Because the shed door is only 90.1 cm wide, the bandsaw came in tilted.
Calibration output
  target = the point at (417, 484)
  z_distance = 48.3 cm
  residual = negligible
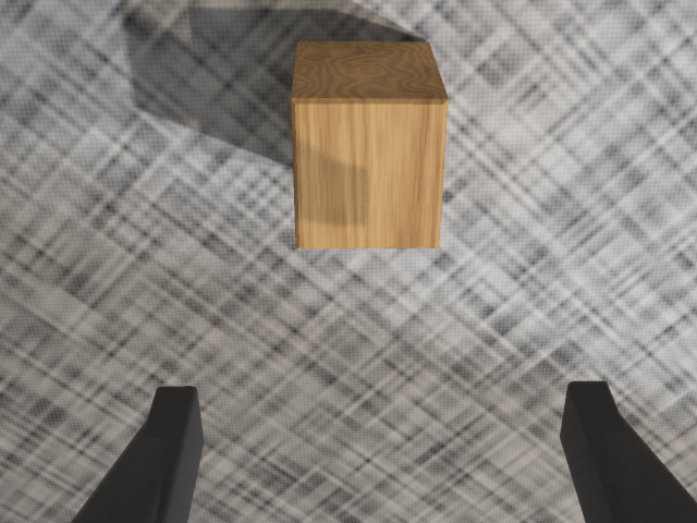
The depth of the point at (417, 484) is 48.3 cm.
